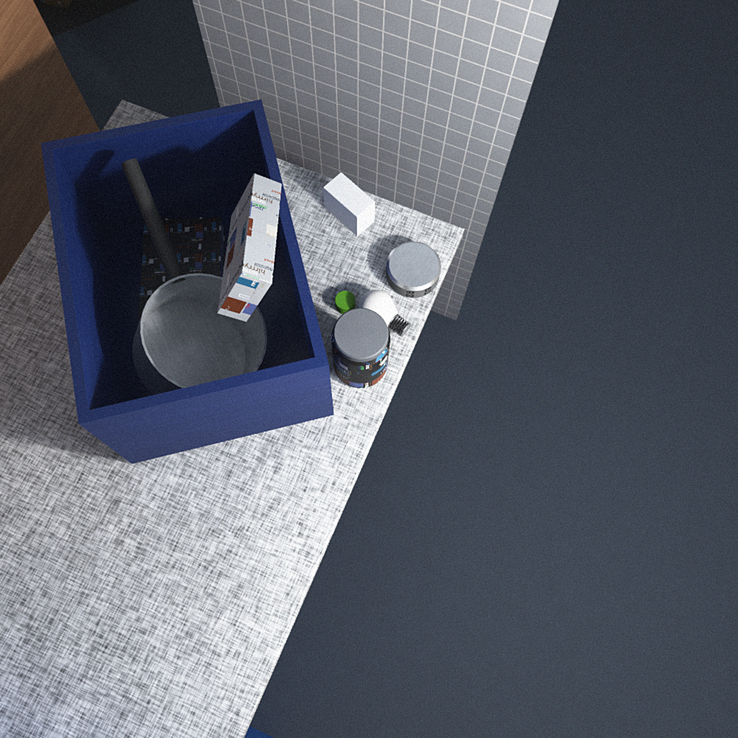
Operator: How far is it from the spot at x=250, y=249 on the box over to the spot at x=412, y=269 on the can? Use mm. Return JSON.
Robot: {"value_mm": 325}
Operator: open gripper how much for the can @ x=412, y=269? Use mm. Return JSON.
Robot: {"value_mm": 84}
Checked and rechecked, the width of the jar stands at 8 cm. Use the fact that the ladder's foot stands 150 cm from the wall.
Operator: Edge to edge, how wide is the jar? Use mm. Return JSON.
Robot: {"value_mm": 80}
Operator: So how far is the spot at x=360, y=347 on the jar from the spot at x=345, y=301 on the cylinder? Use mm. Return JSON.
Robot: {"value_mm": 162}
